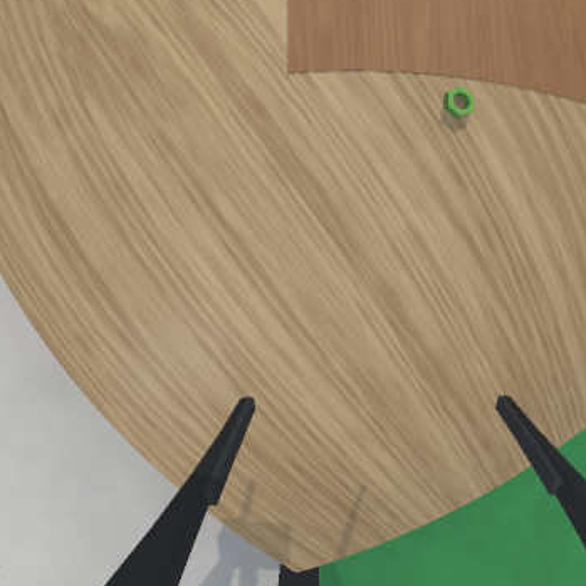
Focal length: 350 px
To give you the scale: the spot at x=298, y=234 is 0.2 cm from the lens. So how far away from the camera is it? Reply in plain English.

I think there's been a mix-up: it looks like 0.202 metres, not 0.2 cm.

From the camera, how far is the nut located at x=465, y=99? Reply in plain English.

Around 0.165 metres.

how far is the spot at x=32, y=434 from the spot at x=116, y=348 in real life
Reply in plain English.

They're about 0.112 metres apart.

